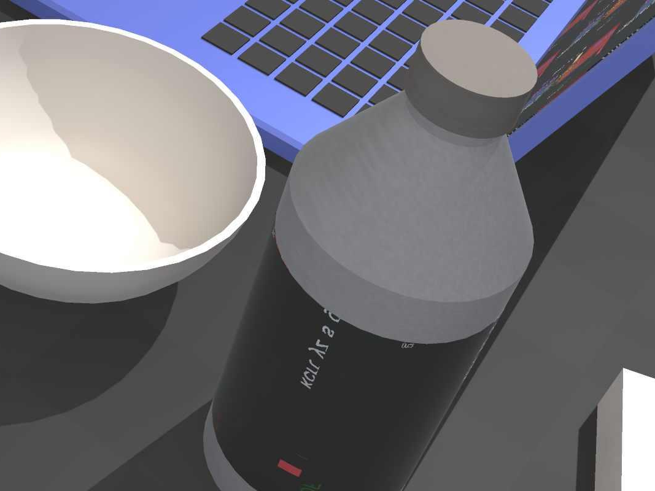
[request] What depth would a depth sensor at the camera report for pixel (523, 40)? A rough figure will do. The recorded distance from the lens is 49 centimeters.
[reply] 49 centimeters
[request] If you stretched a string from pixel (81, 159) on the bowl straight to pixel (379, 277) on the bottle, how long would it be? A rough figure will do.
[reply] 16 centimeters
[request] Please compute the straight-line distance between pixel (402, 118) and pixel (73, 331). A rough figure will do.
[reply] 14 centimeters
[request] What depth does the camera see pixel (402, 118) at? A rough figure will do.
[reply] 25 centimeters
